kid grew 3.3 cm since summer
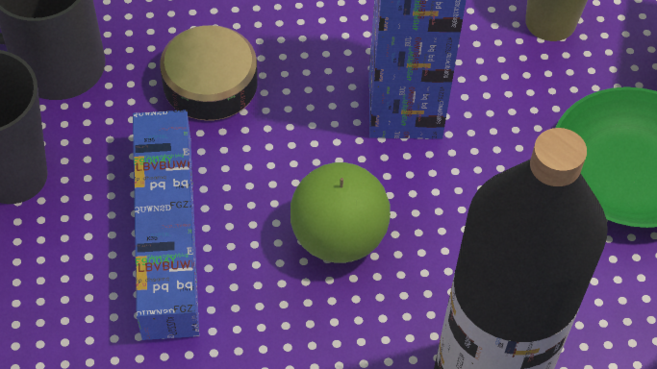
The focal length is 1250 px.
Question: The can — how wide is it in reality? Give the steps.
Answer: Distance from the camera ~ 108.9 cm
Endpoints: (161, 72), (256, 72)
Size in the image = 256 - 161 = 95 px
Real size = distance from the camera * size in the image / focal length = 108.9 * 95 / 1250 = 8.3 cm
